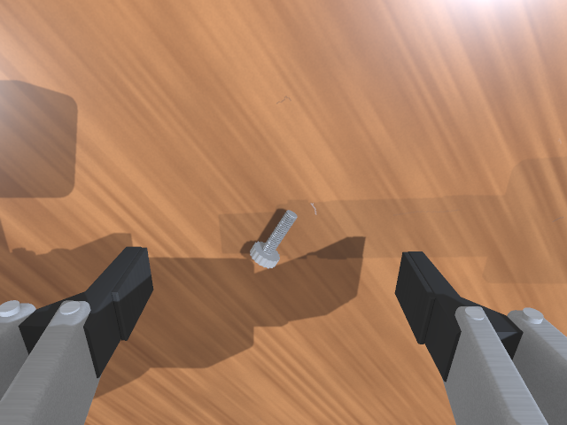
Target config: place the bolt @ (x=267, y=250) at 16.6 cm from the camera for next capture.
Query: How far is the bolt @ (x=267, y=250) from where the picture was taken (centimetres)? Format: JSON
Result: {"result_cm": 14.3}
